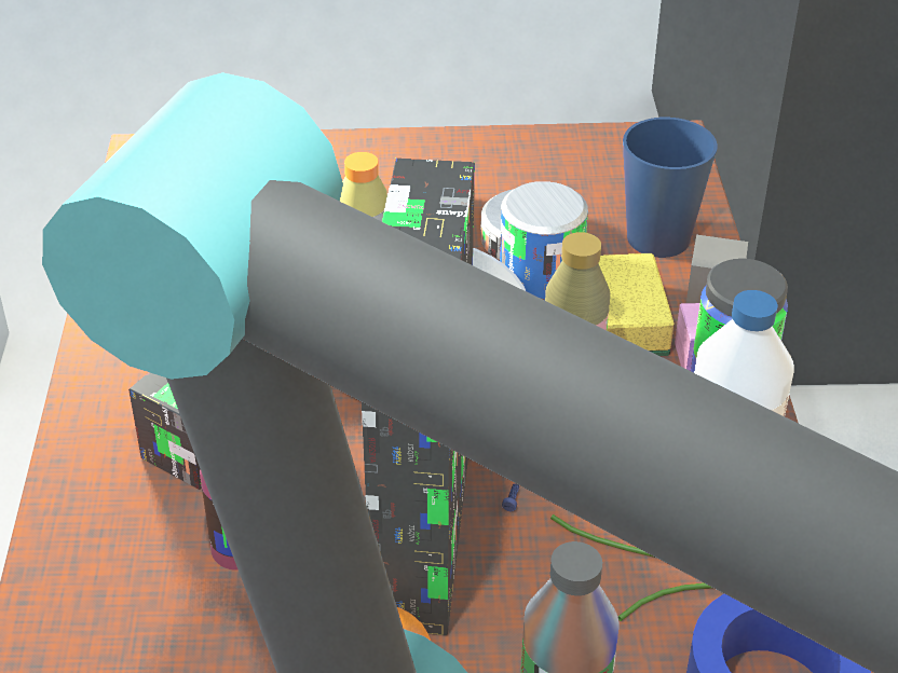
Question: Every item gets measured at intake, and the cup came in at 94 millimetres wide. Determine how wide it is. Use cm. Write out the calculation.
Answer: Actual size ≈ 9.4 cm, as given
Answer: 9.4 cm
